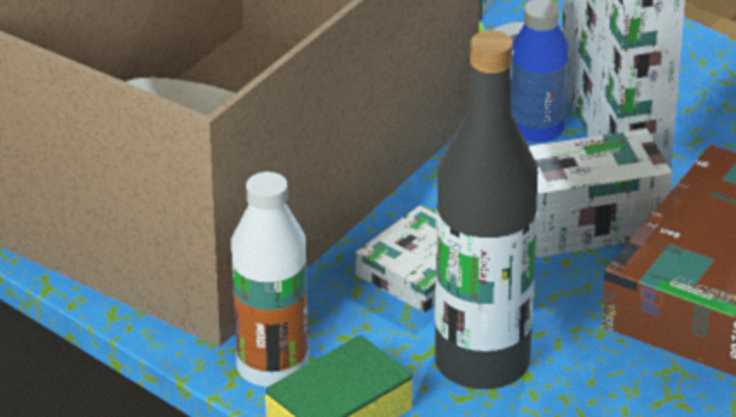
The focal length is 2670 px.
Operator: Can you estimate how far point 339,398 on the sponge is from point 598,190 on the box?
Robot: 31 centimetres or so.
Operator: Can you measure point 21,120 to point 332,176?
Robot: My estimate is 26 centimetres.
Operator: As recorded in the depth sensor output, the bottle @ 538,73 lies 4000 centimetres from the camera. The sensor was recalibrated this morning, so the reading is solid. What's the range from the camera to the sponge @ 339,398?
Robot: Maybe 202 centimetres.
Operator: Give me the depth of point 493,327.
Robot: It's 204 centimetres away.
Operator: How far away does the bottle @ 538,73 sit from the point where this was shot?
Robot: Roughly 230 centimetres. The 4000 centimetres figure must have the wrong number or unit.
